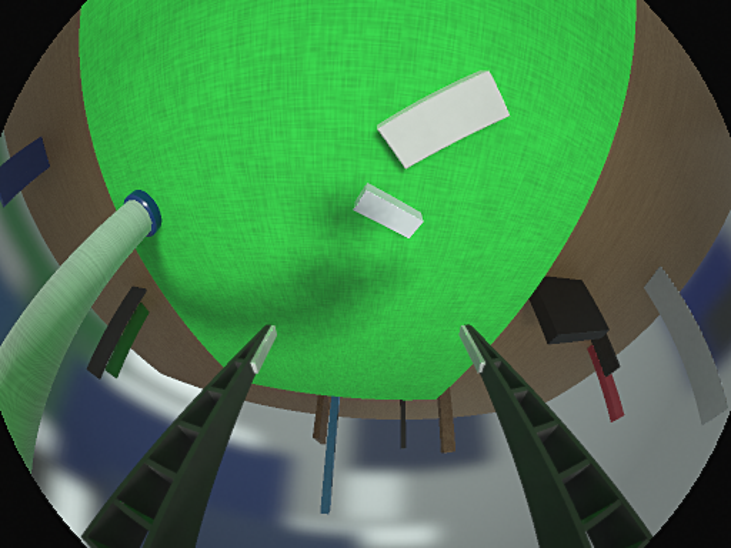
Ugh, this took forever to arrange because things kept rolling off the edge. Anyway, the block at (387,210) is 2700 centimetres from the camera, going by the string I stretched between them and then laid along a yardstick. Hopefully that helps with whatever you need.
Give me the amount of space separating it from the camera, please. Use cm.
That 2700 centimetres doesn't fit this picture. I'd estimate 27.5 centimetres.

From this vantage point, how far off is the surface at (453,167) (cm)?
25.2 centimetres

